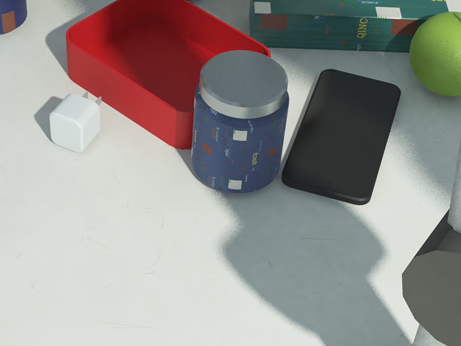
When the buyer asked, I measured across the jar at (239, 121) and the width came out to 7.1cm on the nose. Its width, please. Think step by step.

True size ≈ 7.1 cm (as stated)
No estimate is needed, so the answer is 7.1 cm.
